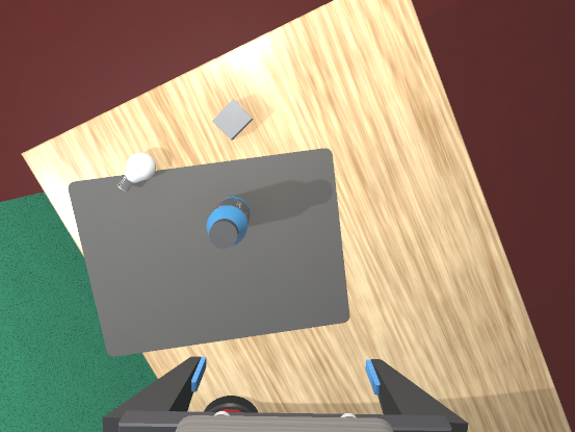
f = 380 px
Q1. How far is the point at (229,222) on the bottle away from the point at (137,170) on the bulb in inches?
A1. ~6.2 inches

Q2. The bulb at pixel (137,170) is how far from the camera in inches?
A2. ~18.8 inches

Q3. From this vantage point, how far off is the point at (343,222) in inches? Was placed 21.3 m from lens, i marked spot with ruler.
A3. I think there's been a mix-up: it looks like 21.3 inches, not 21.3 m.

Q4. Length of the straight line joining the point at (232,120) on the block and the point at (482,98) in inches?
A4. ~49.2 inches

